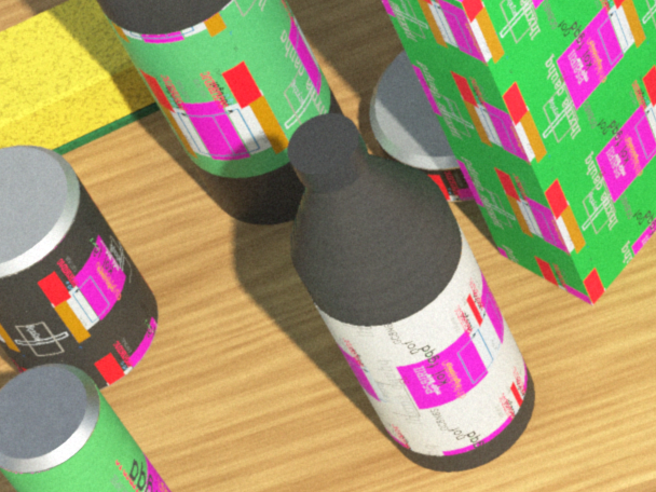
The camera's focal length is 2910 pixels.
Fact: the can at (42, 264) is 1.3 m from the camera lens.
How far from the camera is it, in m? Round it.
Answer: 1.3 m.
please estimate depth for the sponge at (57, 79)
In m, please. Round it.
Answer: 1.45 m.
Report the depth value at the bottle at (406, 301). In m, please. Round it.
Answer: 1.19 m.
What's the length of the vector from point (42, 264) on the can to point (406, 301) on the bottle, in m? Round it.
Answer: 0.19 m.
